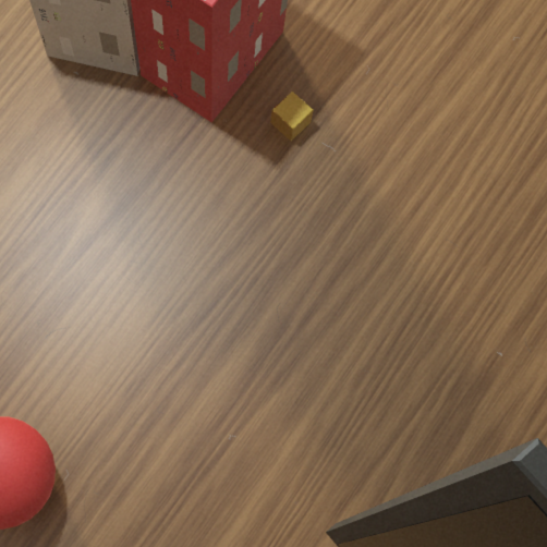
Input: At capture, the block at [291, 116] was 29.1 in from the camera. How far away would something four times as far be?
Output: Going by the figure you gave, it's 116.4 in.
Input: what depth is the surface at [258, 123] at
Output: Depth: 29.9 in.
